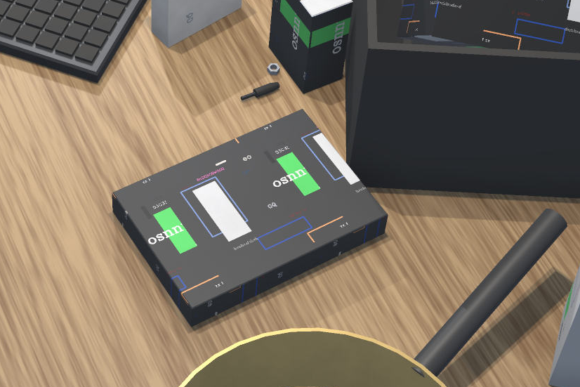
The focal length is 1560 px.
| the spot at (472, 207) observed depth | 1.3 meters |
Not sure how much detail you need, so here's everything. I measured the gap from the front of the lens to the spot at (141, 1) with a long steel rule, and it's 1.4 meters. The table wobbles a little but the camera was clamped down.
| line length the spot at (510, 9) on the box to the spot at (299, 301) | 0.28 meters |
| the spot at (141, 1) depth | 1.4 meters |
